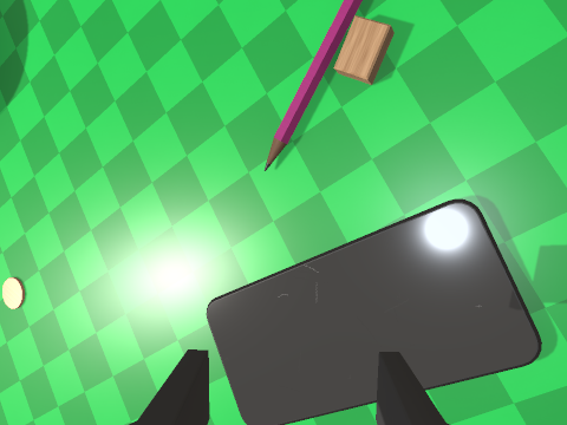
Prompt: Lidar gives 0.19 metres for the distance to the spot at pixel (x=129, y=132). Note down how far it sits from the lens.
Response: 0.19 metres.

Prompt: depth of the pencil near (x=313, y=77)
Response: Approx. 0.142 metres.

